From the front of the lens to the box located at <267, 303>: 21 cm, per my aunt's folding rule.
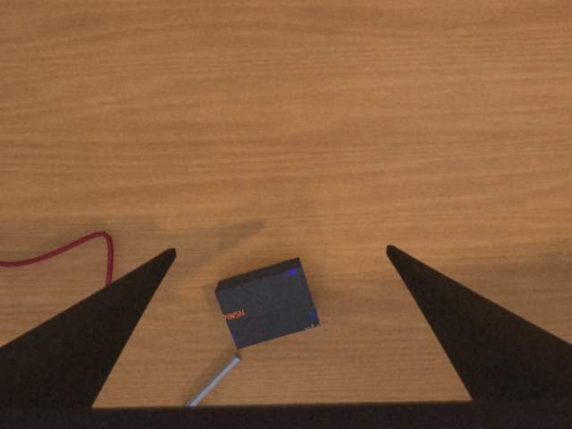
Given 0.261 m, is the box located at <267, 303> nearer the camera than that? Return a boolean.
true
